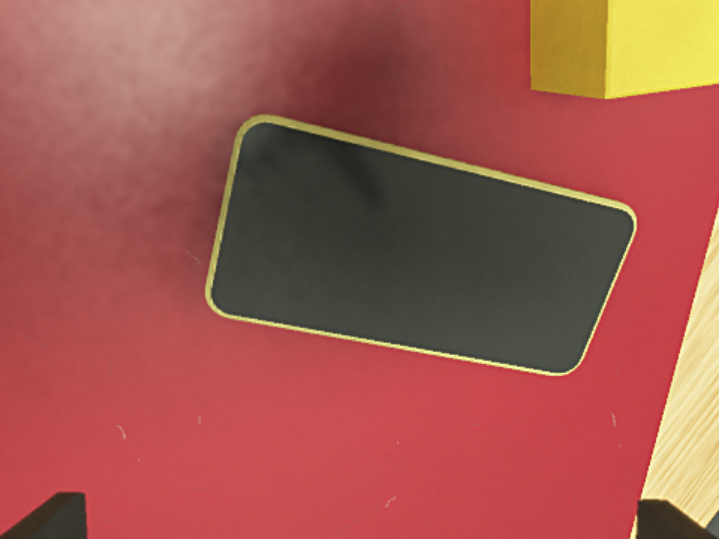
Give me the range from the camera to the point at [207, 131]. It's about 194 mm away.
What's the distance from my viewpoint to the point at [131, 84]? The point at [131, 84] sits about 186 mm away.
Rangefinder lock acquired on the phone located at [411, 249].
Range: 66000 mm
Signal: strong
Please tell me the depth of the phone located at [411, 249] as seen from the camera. About 210 mm, going by the photo. Is 66000 mm a typo?
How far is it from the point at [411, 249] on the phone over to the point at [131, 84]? Roughly 105 mm.
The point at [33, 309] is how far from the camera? Maybe 204 mm.
